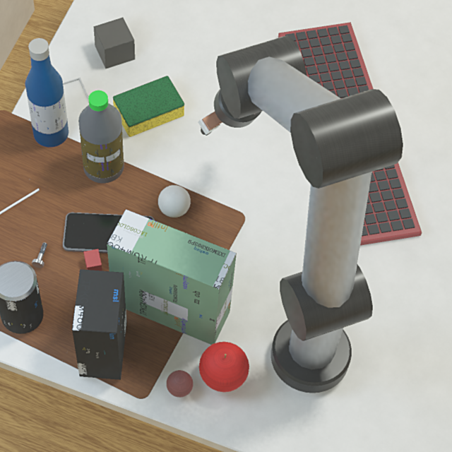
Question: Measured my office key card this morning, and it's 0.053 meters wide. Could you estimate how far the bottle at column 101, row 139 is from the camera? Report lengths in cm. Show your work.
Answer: Real size ≈ 6.4 cm
Endpoints: (80, 137), (121, 135)
Size in pixels = √((121 − 80)² + (137 − 135)²) = 41 px
Focal length ≈ 1180 px
Depth = focal length × real size / size in pixels = 1180 × 6.4 / 41 = 184.2 cm
